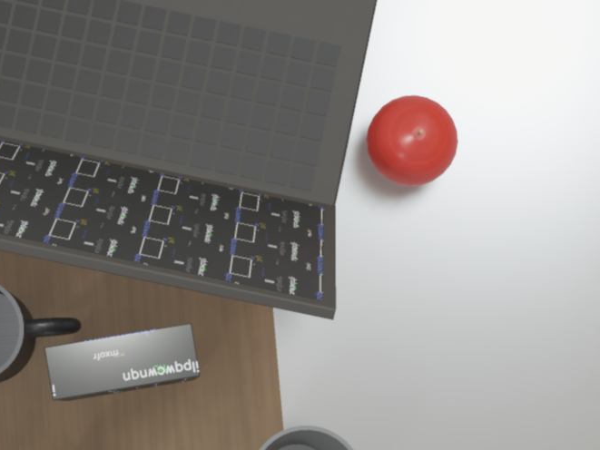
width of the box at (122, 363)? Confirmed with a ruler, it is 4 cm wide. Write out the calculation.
True span = 4.0 cm (from the question)
Answer: 4.0 cm
